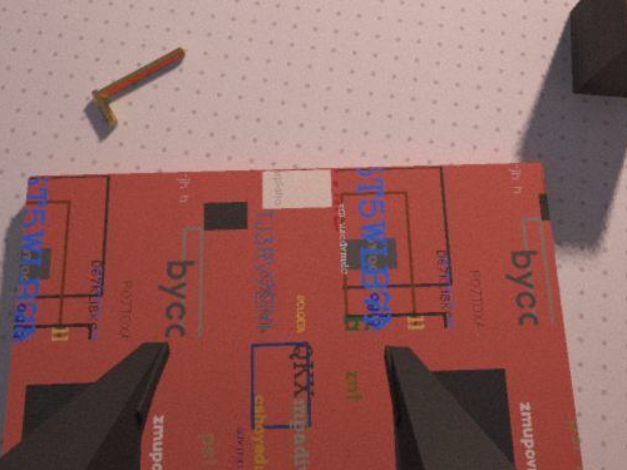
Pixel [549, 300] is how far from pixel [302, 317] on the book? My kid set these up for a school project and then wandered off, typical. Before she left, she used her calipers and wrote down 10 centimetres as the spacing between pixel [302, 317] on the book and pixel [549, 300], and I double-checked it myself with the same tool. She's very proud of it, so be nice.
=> 10 centimetres
